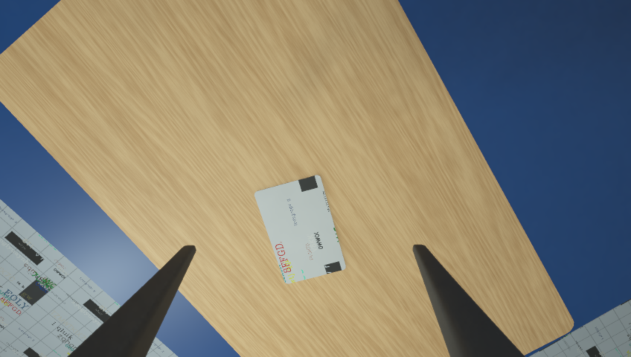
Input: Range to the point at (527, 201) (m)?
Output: approximately 0.235 metres
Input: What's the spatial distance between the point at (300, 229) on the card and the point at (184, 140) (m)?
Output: approximately 0.113 metres
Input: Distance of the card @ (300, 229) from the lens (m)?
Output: approximately 0.237 metres
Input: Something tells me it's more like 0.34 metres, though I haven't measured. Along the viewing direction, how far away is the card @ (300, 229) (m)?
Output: approximately 0.237 metres
